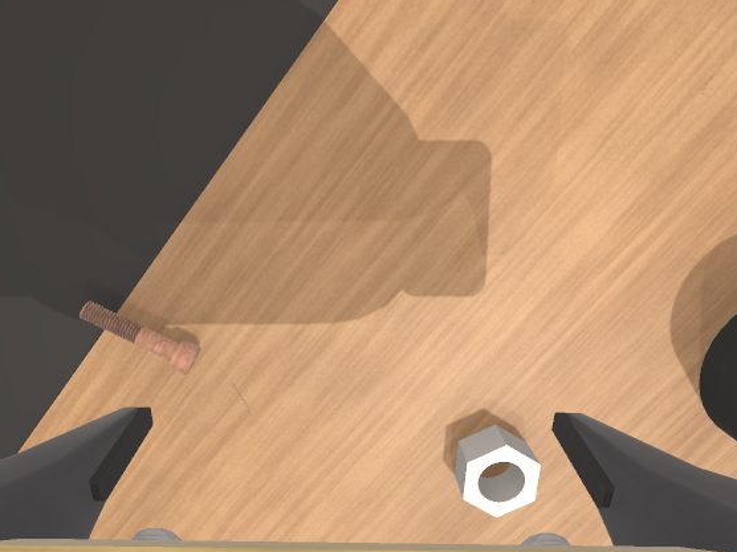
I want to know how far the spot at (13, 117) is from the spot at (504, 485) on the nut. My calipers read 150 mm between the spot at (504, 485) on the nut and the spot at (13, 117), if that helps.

150 mm

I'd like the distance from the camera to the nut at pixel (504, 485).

132 mm

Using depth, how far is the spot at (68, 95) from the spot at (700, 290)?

157 mm

